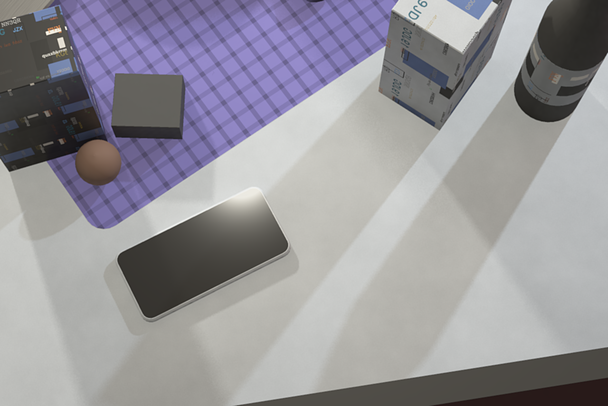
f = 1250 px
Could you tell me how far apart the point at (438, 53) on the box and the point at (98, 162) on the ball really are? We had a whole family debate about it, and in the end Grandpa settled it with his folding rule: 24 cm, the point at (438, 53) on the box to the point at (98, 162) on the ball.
The direct distance between the point at (438, 53) on the box and the point at (98, 162) on the ball works out to 24 cm.
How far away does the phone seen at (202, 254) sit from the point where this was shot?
The camera sees the phone seen at (202, 254) at a depth of 84.3 cm.
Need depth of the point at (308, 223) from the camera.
Relative to the camera, the point at (308, 223) sits at a depth of 85.7 cm.
